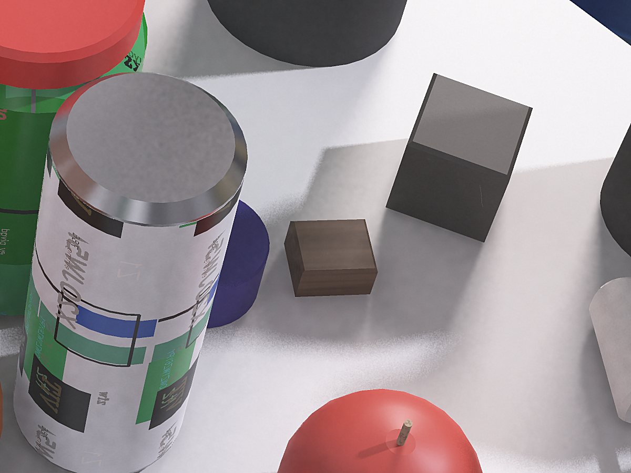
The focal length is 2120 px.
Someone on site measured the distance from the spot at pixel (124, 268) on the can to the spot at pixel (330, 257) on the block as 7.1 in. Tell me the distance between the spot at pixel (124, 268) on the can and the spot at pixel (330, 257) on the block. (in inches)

7.1 in

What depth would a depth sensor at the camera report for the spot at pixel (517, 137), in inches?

34.4 in

